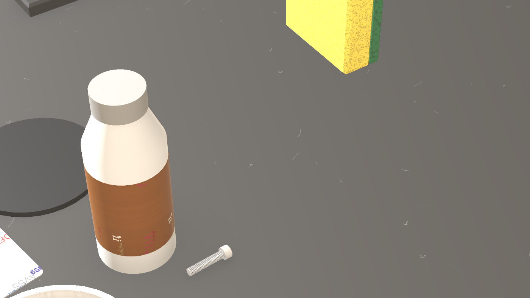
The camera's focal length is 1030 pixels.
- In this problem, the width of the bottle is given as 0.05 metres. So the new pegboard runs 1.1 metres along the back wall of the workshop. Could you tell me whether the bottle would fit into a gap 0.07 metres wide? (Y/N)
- Y.
